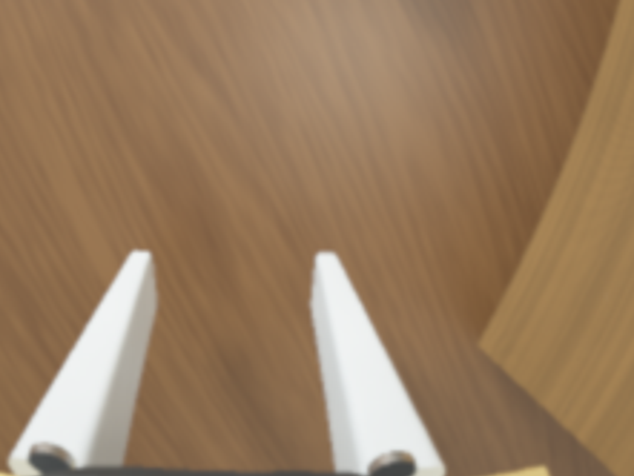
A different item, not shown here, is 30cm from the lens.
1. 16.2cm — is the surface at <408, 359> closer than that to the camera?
yep
